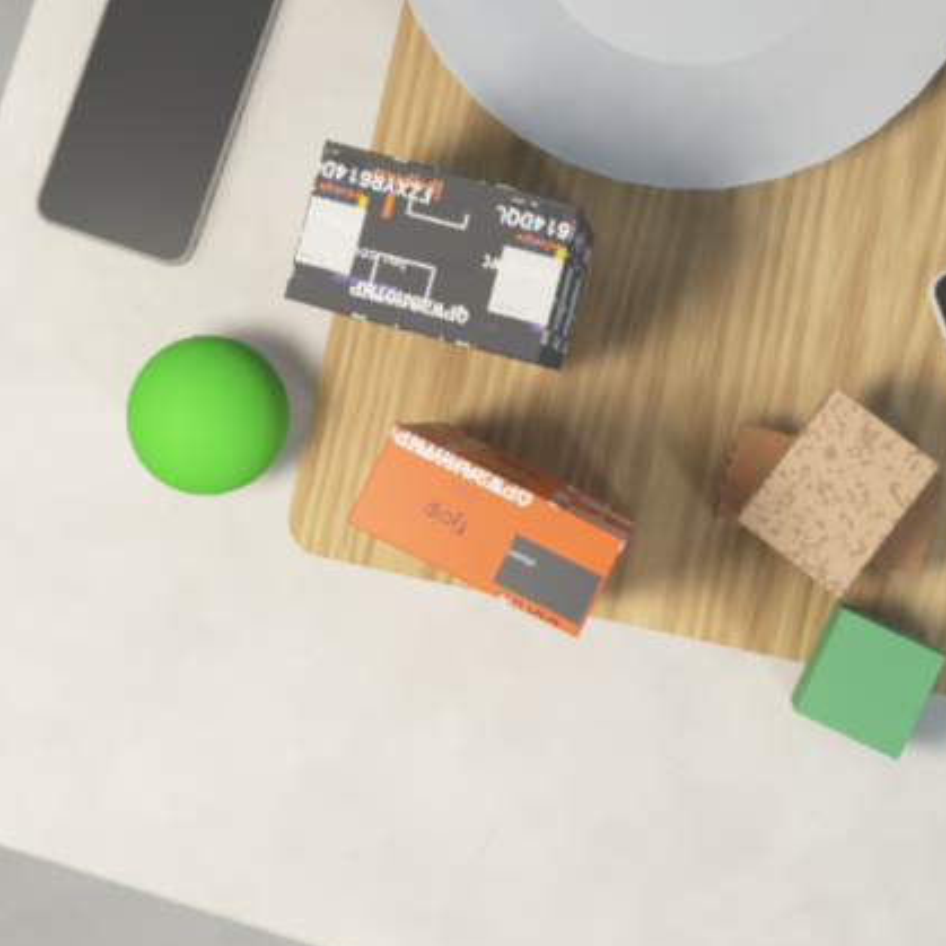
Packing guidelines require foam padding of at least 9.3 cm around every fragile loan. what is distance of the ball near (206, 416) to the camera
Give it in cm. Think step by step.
True size ≈ 6.4 cm
Opposite edges: (127, 415), (287, 415)
Size in pixels = 287 - 127 = 160 px
Focal length ≈ 2410 px
Distance from the camera = focal length × true size / size in pixels = 2410 × 6.4 / 160 = 96.4 cm
